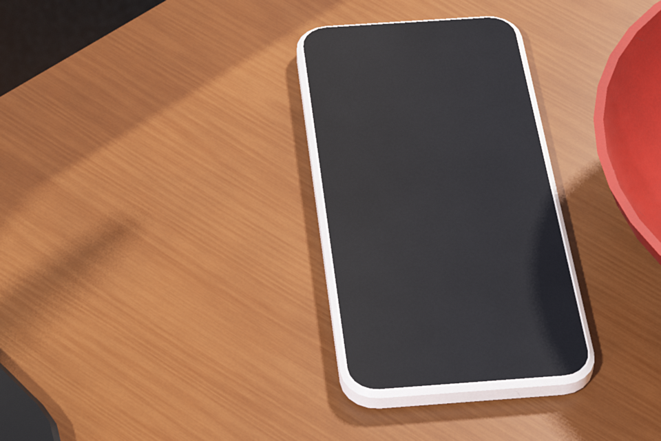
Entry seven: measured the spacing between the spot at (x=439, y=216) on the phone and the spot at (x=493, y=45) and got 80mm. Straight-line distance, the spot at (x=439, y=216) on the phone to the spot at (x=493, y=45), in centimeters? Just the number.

8

